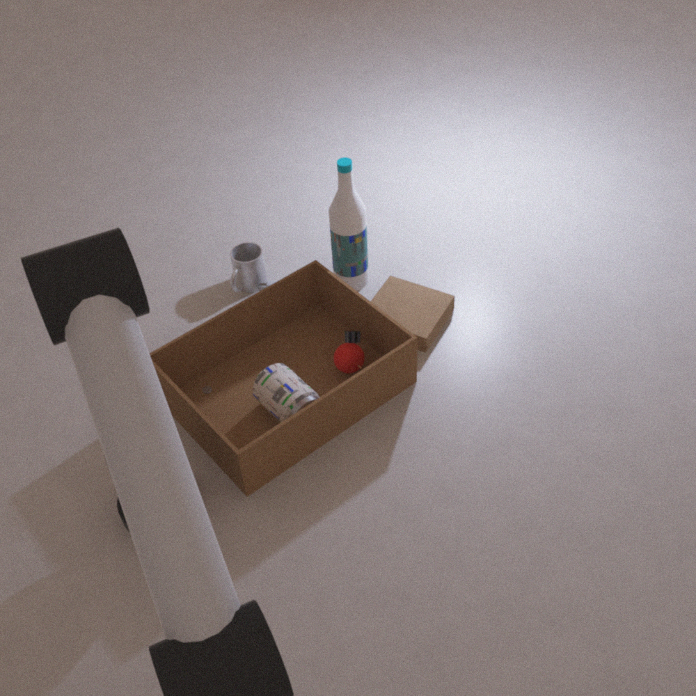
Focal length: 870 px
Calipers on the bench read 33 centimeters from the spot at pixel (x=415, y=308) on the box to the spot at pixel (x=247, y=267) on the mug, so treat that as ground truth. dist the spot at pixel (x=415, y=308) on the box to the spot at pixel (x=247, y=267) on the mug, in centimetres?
33 centimeters
